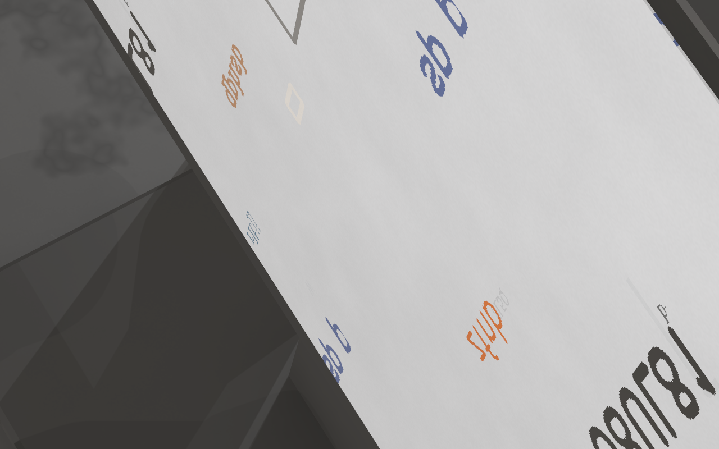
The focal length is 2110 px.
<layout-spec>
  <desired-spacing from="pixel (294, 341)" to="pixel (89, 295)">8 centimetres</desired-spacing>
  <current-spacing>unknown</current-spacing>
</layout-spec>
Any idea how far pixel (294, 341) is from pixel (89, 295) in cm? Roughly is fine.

~7 centimetres.

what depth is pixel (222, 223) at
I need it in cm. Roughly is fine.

~73 centimetres.

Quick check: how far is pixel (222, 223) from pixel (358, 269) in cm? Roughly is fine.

~18 centimetres.

